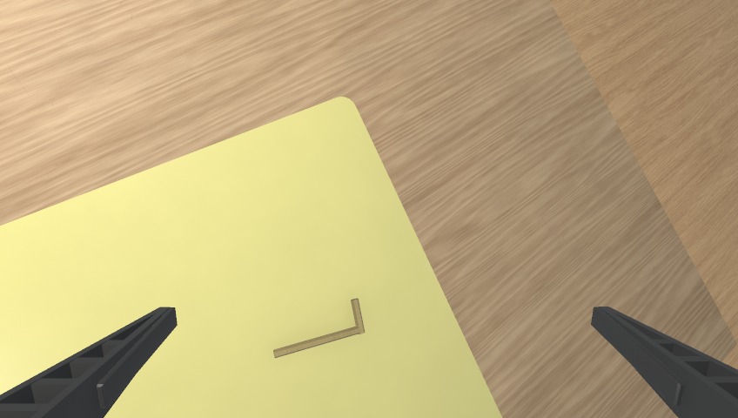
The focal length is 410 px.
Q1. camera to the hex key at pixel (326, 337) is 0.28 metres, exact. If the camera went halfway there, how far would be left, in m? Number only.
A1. 0.14

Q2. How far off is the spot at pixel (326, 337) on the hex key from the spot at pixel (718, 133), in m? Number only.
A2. 1.6

